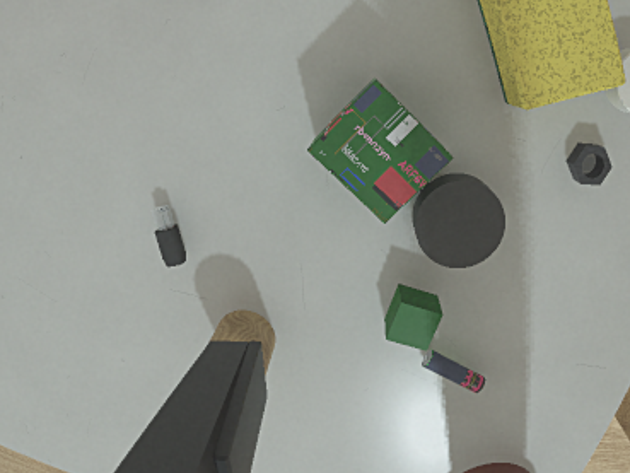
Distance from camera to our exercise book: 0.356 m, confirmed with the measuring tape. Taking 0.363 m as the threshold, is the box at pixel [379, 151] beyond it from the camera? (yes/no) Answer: no
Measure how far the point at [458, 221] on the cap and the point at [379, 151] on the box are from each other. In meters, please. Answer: 0.075 m
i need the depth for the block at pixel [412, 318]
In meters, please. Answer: 0.326 m
